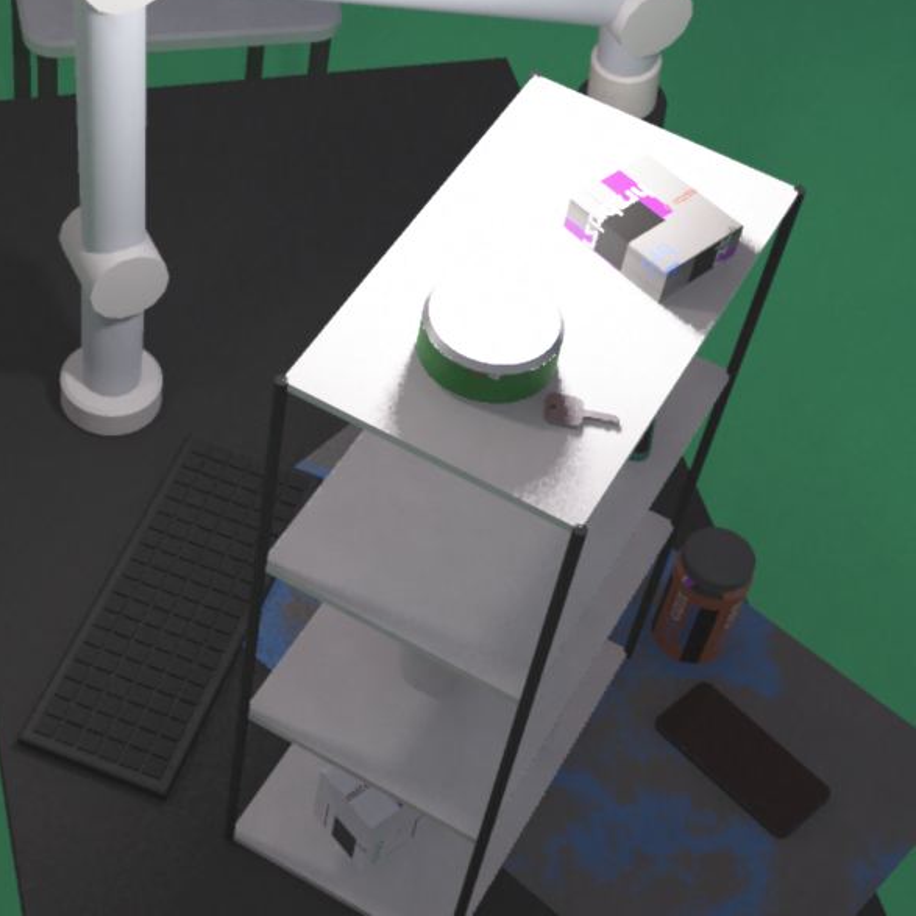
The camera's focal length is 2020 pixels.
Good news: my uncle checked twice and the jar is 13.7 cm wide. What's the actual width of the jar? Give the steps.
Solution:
True span ≈ 13.7 cm (your figure)
Answer: 13.7 cm
